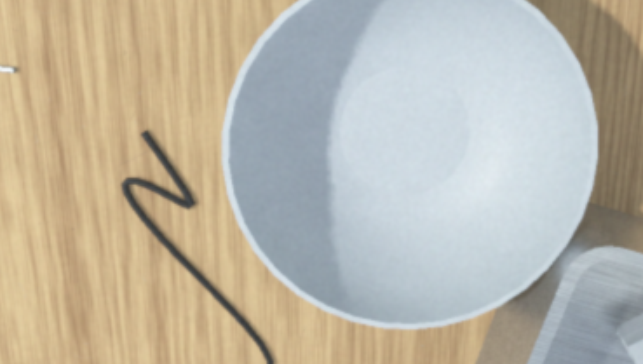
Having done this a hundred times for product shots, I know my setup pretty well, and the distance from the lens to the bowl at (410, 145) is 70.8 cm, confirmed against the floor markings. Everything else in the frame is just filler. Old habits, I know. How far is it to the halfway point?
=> 35.4 cm
